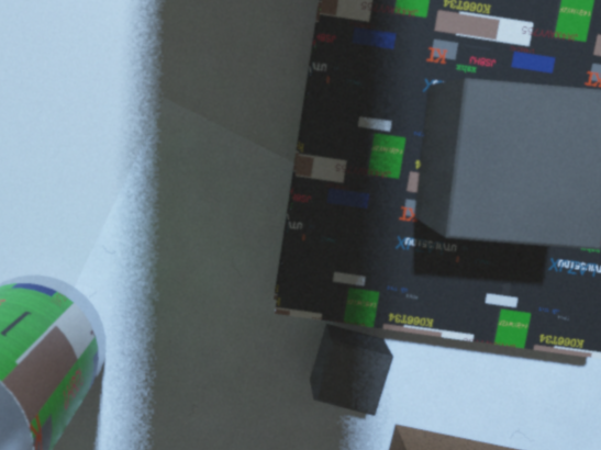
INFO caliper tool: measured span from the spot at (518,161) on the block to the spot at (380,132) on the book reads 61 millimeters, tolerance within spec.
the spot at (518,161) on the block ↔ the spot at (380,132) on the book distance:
61 millimeters
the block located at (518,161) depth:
232 millimeters
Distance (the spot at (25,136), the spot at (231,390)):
135 millimeters
